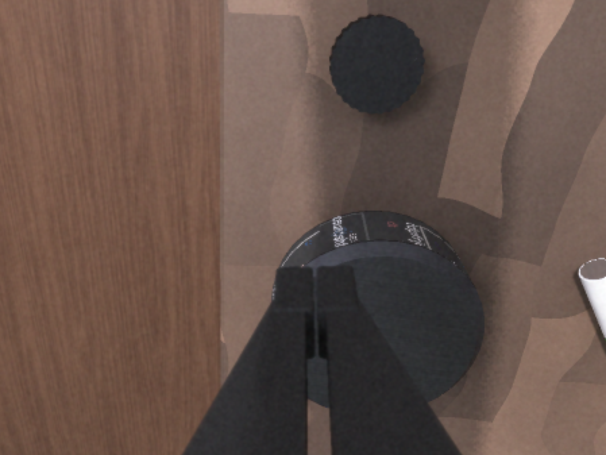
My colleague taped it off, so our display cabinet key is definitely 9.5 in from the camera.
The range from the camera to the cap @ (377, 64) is 6.6 in.
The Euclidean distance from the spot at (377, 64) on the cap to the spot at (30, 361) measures 53.1 in.
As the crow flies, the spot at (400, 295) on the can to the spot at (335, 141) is 2.5 in.
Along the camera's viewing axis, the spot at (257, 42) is 7 in out.
